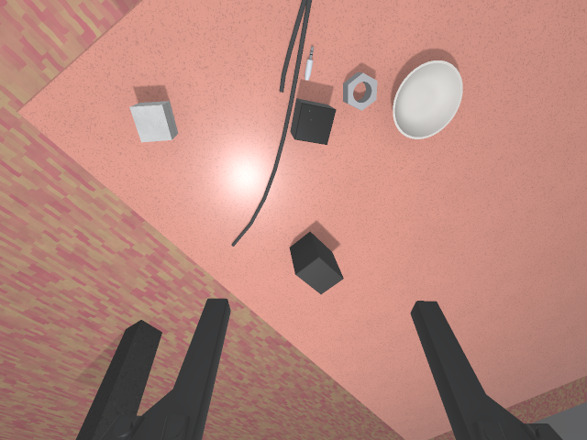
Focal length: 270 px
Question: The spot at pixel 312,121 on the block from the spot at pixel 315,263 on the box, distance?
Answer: Straight-line distance, the spot at pixel 312,121 on the block to the spot at pixel 315,263 on the box: 8.2 inches.

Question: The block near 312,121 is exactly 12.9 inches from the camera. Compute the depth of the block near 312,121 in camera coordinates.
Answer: Along the camera's viewing axis, the block near 312,121 is 12.9 inches out.

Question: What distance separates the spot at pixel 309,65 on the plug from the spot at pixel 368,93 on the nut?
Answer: Going straight from the spot at pixel 309,65 on the plug to the spot at pixel 368,93 on the nut covers 3.4 inches.

